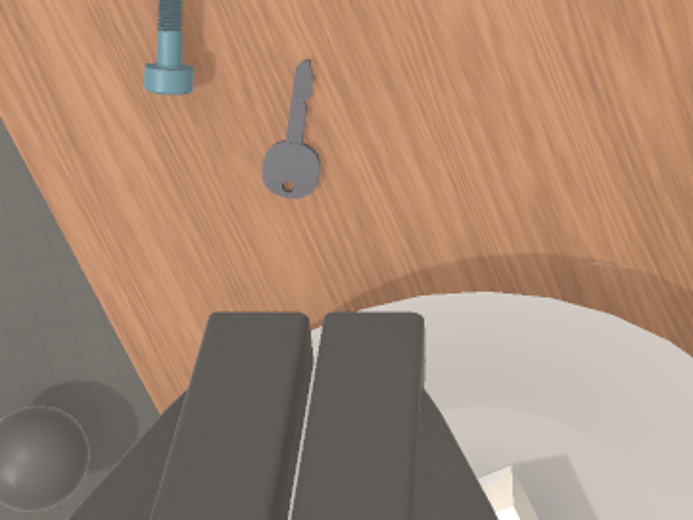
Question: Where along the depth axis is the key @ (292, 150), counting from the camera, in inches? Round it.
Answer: Roughly 14 in from the viewpoint.

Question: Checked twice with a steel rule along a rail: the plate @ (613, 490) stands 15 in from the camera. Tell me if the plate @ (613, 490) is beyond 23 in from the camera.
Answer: No.

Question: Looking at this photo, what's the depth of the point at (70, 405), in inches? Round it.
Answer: Depth: 16 in.

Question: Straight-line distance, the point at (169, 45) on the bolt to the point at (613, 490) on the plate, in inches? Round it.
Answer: 8 in

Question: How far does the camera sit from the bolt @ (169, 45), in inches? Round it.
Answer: Depth: 14 in.

